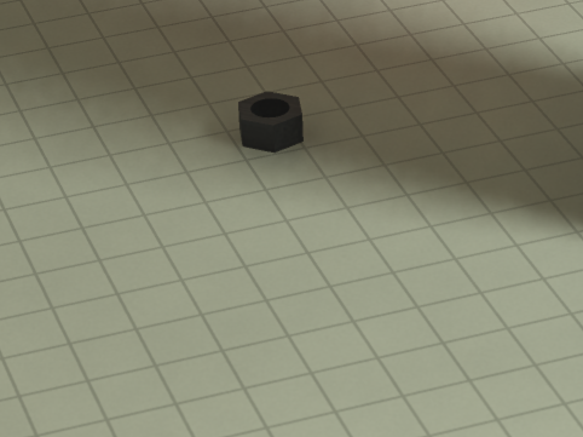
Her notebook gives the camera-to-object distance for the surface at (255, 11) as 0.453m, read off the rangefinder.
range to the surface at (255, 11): 0.453m
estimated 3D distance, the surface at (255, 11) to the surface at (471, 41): 0.039m
